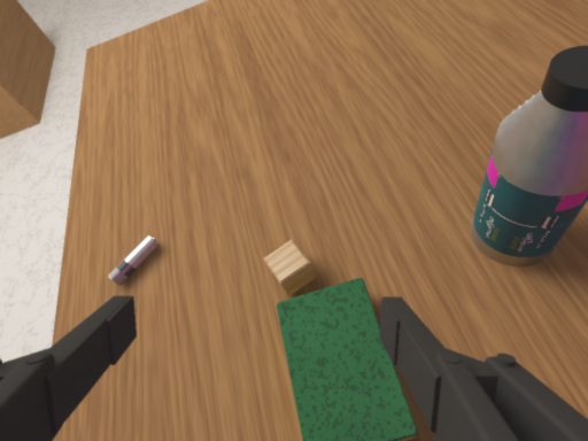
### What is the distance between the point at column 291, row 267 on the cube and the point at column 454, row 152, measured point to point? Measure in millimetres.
roughly 184 millimetres

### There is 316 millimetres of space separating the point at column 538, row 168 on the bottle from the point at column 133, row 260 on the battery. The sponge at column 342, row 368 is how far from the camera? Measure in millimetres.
roughly 236 millimetres

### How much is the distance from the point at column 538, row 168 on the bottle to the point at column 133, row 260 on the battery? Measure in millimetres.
316 millimetres

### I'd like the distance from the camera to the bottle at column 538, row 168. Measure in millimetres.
roughly 194 millimetres

